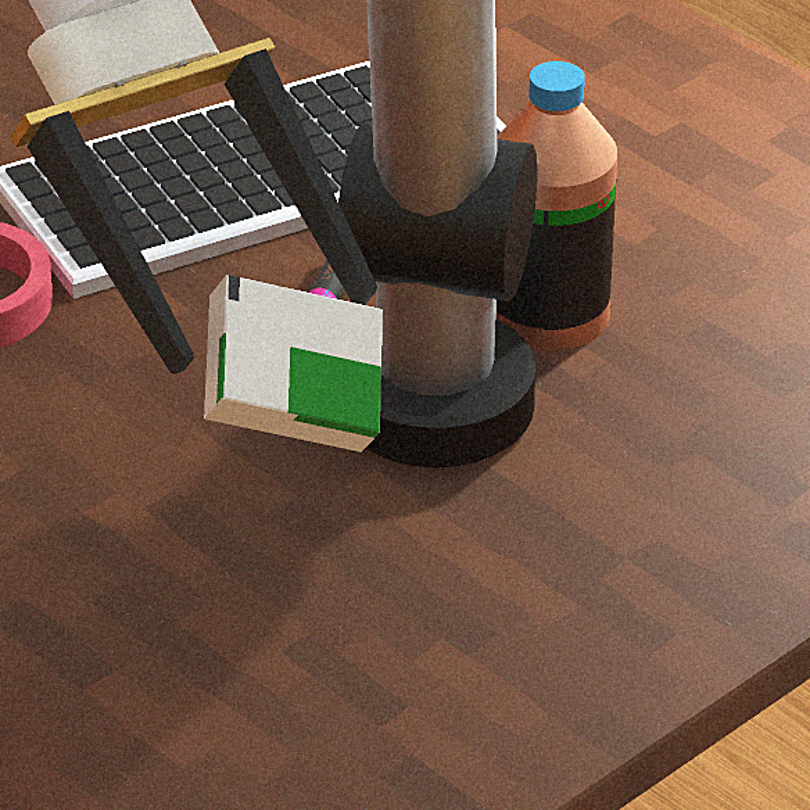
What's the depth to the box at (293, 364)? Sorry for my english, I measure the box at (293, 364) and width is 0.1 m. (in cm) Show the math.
True size = 10.0 cm (from the question)
Edges: (208, 345), (380, 381)
Size in pixels = √((380 − 208)² + (381 − 345)²) = 176 px
Focal length ≈ 3690 px
Distance = focal length × true size / size in pixels = 3690 × 10.0 / 176 = 209.7 cm
